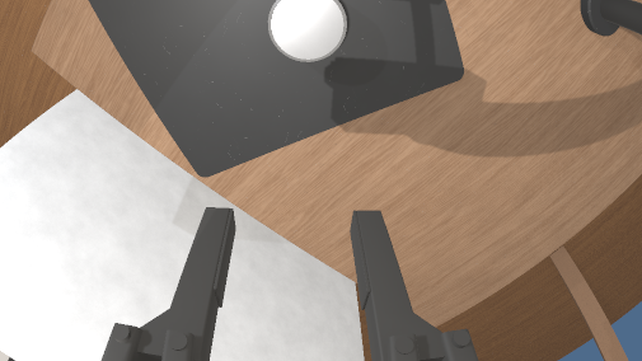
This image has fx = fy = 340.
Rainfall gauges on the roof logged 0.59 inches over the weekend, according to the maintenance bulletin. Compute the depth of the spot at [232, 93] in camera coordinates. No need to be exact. Its depth is about 16 inches.
